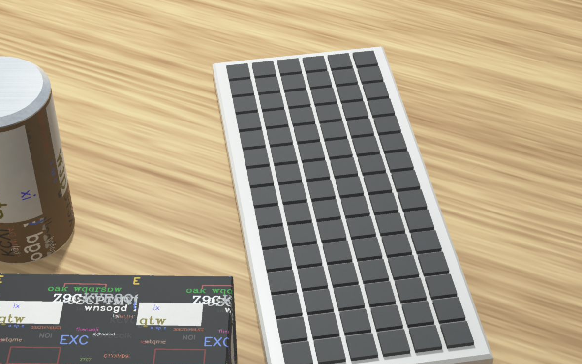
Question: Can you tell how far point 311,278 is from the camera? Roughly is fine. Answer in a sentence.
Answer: The distance between the lens and point 311,278 is 74cm.

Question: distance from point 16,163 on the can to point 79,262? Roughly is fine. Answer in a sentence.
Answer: The distance from point 16,163 on the can to point 79,262 is 9cm.

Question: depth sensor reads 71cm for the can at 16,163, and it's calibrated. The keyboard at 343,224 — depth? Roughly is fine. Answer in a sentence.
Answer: The camera is separated from the keyboard at 343,224 by 77cm.

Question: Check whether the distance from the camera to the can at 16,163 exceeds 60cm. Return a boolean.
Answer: true

